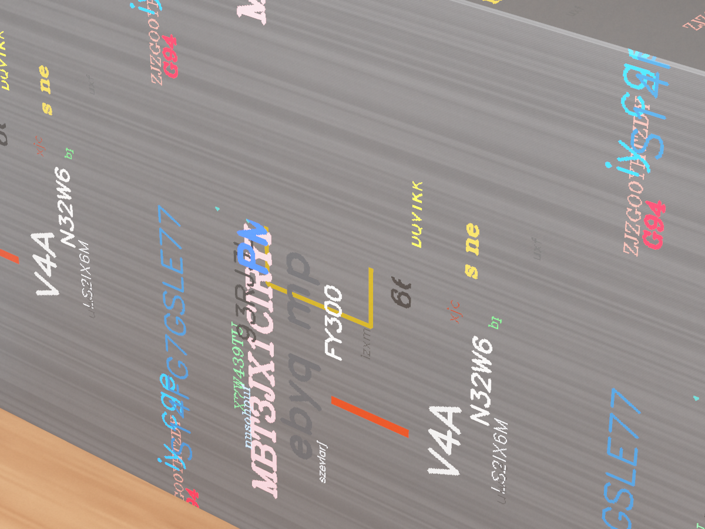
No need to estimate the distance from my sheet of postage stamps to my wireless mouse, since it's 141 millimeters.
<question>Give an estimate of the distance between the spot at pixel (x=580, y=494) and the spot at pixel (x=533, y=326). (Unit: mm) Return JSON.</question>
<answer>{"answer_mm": 47}</answer>
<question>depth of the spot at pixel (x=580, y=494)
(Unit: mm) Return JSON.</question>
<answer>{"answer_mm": 515}</answer>
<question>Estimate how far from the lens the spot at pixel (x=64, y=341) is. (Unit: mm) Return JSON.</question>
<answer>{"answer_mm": 629}</answer>
